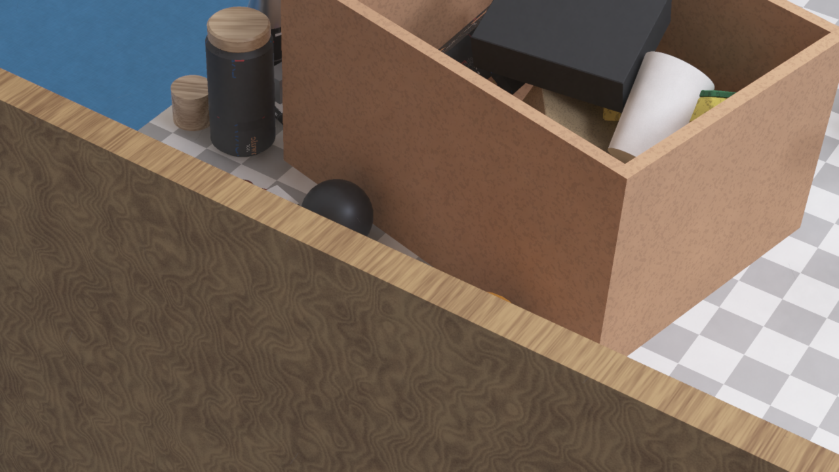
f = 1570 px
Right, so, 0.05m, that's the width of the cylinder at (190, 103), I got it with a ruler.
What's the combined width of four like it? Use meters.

0.2

